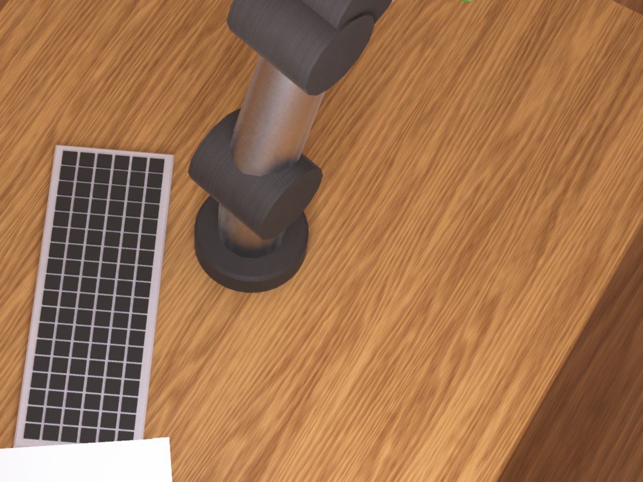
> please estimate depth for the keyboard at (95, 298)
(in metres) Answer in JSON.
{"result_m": 2.25}
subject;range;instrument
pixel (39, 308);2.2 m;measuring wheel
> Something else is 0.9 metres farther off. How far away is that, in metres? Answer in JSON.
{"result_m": 3.1}
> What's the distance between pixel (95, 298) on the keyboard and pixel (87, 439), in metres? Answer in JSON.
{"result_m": 0.16}
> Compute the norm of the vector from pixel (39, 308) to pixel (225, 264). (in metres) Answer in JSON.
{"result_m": 0.2}
